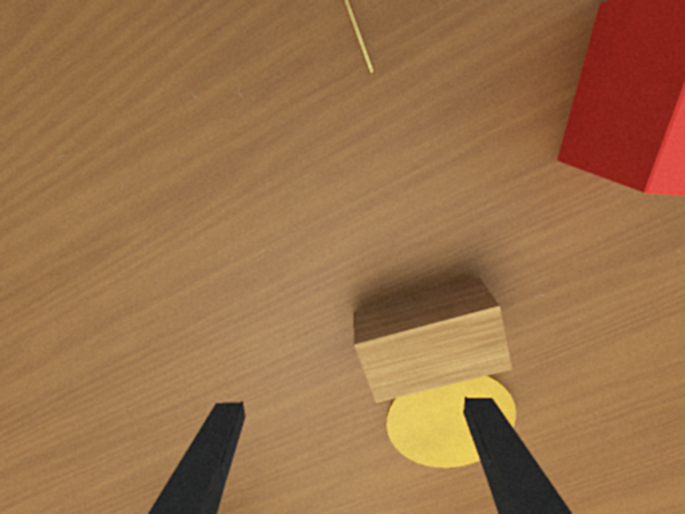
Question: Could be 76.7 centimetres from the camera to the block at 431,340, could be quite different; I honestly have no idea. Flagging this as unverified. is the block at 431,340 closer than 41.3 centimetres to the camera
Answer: Yes

